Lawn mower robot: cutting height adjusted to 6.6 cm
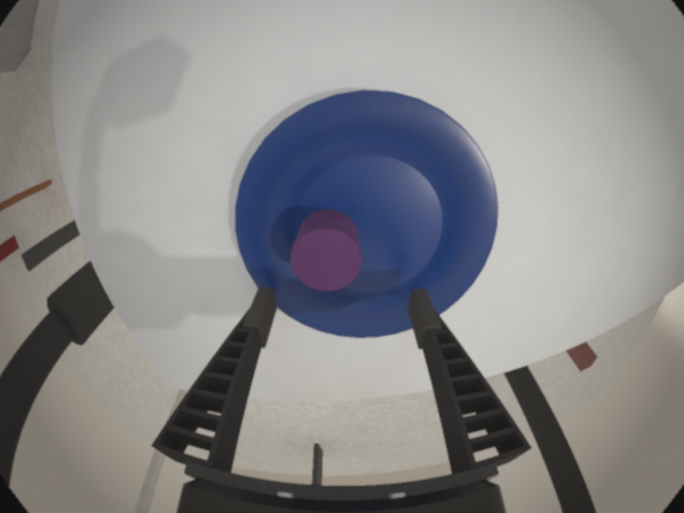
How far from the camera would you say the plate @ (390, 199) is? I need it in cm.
14.9 cm
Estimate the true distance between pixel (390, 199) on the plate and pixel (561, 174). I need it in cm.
14.3 cm
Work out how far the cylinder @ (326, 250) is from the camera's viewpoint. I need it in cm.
12.9 cm
